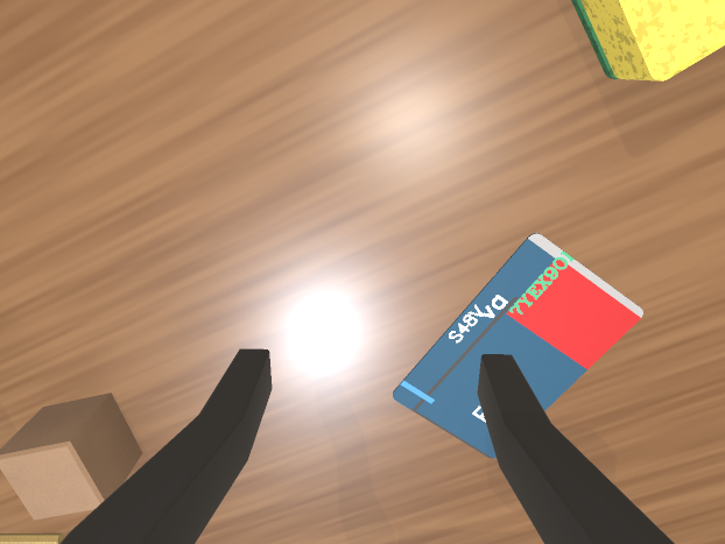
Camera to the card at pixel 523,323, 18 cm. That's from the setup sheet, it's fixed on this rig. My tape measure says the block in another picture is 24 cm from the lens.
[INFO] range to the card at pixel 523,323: 18 cm.
